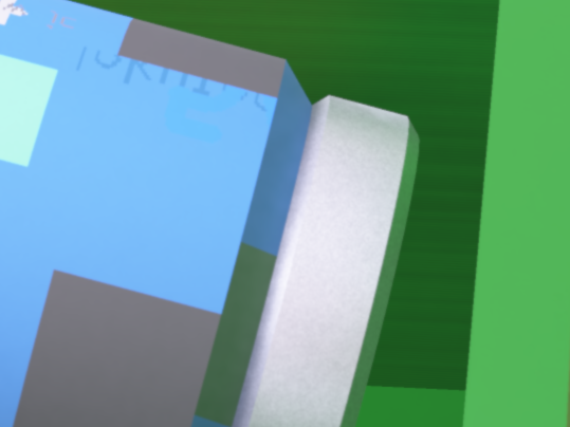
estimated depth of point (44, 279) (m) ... 0.38
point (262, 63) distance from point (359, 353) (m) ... 0.05
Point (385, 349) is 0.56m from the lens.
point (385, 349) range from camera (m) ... 0.56
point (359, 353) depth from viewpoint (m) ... 0.38
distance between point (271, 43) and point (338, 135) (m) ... 0.13
